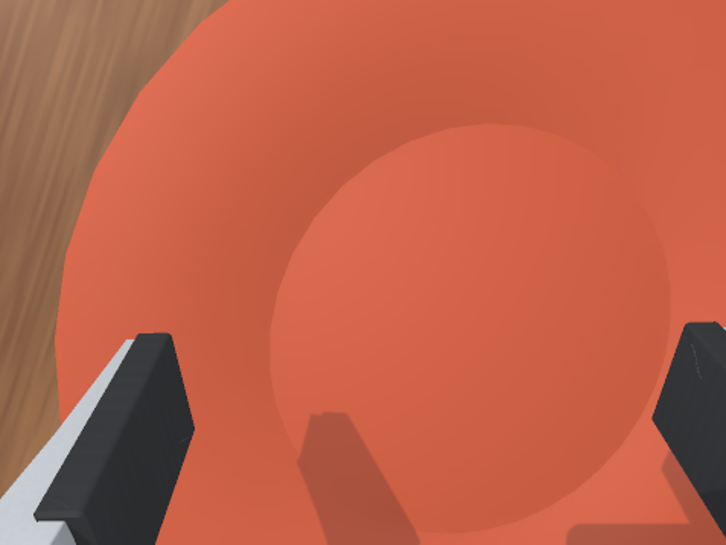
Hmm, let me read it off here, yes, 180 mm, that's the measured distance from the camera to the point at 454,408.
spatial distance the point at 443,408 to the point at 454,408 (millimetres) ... 4
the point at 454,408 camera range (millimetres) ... 180
